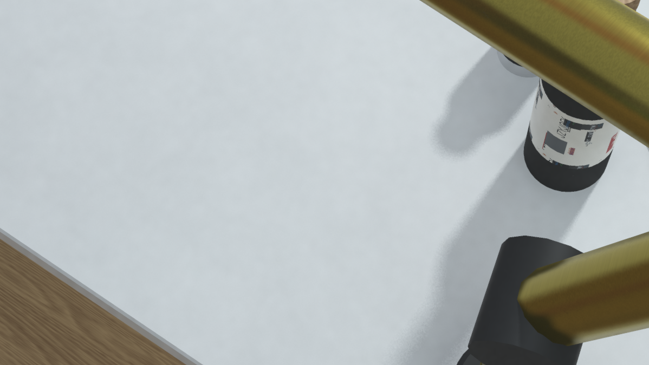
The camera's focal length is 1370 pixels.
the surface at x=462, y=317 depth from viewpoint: 930 millimetres
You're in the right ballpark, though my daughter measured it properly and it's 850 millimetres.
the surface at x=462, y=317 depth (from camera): 850 millimetres
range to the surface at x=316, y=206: 883 millimetres
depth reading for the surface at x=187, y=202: 887 millimetres
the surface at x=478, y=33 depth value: 529 millimetres
